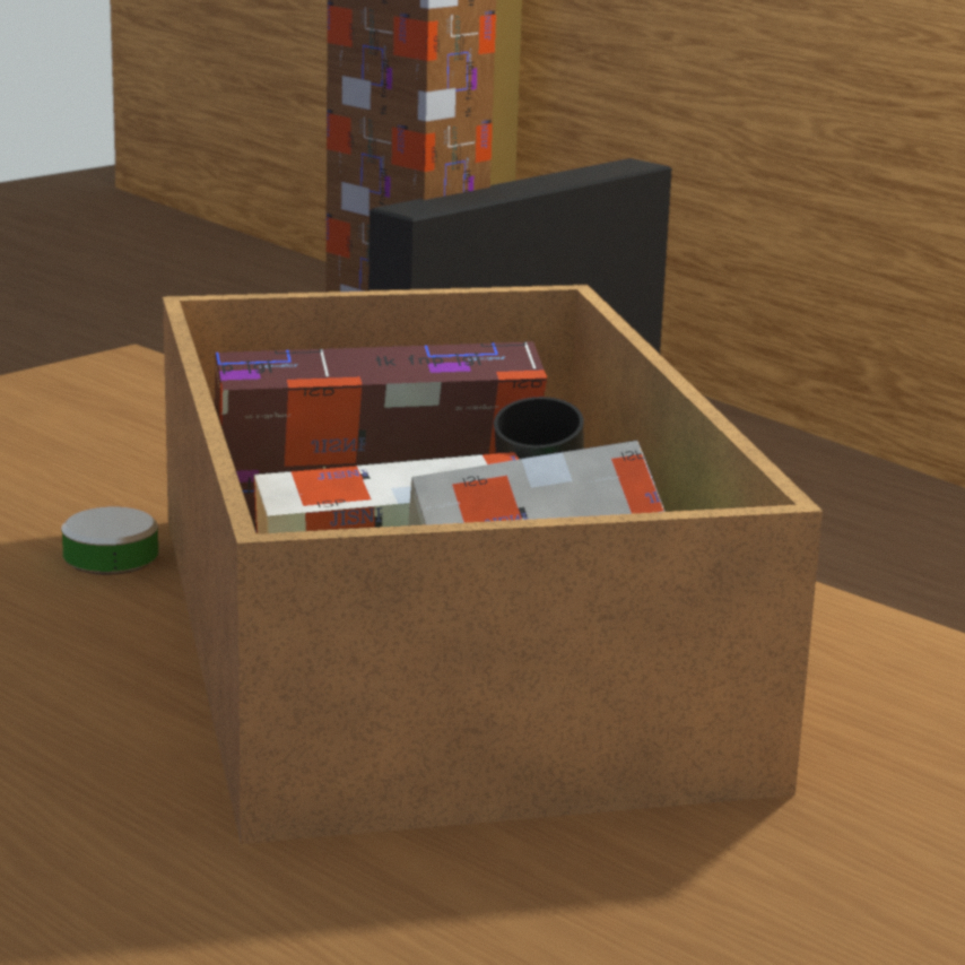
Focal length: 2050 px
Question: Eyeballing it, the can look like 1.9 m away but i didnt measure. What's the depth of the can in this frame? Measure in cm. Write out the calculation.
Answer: Actual size ≈ 8.3 cm
Edge pixels: (62, 541), (157, 541)
Size in pixels = 157 − 62 = 95 px
Distance from the camera = focal length × actual size ÷ size in pixels = 2050 × 8.3 ÷ 95 = 179.1 cm
